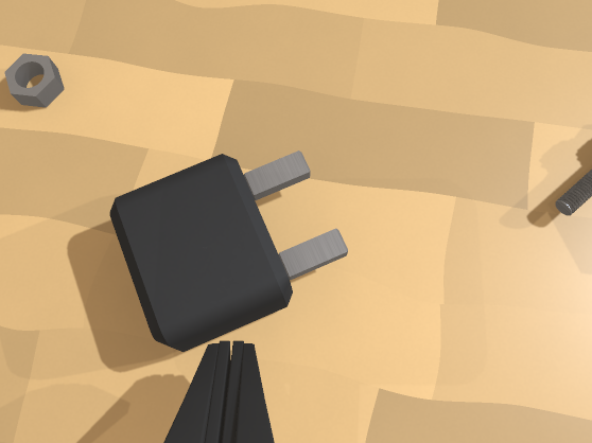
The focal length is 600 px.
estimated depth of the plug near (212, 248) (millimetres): 133
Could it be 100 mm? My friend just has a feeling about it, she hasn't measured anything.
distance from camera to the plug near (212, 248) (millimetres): 133
